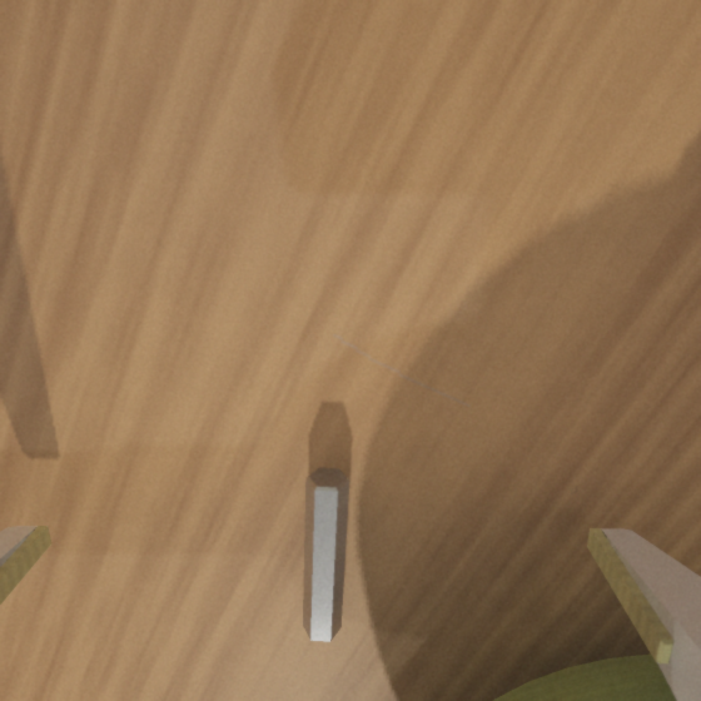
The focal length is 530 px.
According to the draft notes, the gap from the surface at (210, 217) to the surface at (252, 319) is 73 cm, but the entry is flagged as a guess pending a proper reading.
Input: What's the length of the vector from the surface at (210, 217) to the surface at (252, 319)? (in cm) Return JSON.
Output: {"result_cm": 2}
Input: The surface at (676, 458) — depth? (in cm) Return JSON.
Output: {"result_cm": 10.7}
